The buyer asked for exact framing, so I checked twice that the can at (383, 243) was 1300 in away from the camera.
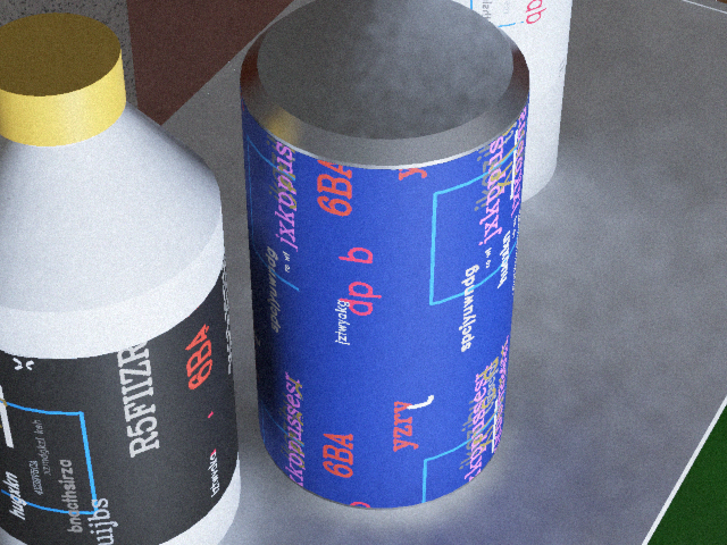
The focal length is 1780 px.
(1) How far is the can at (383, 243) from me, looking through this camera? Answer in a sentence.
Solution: It looks closer to 15.6 in, so I'd double-check that 1300 in.
